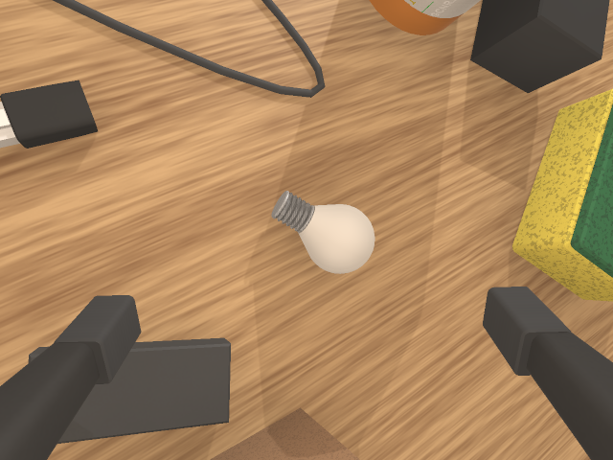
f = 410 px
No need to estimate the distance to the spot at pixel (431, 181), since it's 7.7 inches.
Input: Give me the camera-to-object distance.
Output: 7.7 inches
